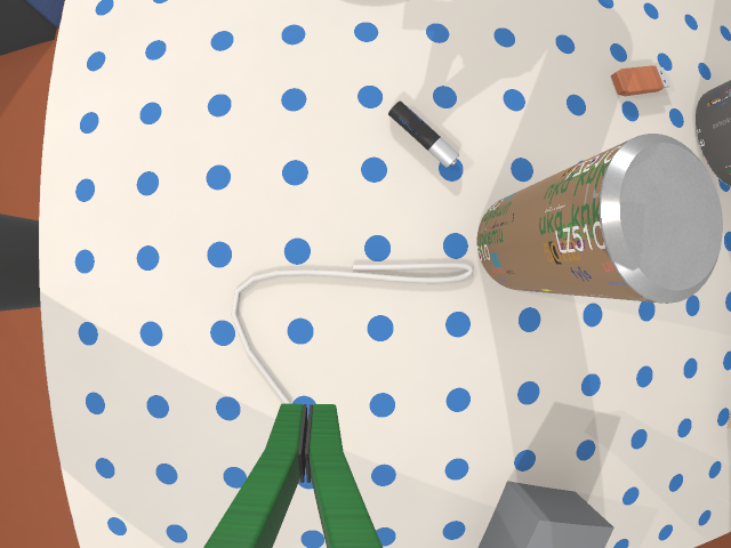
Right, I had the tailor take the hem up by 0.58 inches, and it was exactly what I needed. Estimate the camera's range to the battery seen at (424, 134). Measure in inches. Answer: Roughly 9.4 inches
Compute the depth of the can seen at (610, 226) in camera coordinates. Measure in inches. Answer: Roughly 4.7 inches
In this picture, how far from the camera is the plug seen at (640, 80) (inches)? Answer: Roughly 9.8 inches
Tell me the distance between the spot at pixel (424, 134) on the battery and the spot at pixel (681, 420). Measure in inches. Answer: Roughly 10.2 inches
